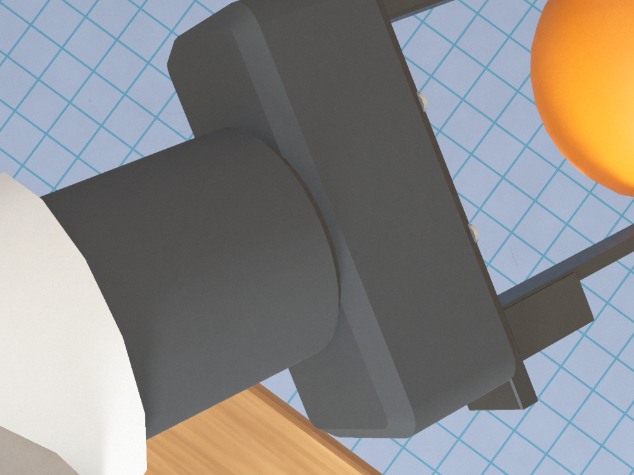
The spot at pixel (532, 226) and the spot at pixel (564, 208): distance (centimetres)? 4cm.
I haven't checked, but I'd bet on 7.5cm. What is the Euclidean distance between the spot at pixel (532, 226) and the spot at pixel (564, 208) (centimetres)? 4cm.
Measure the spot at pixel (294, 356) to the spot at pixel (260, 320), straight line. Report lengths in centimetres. 2cm.
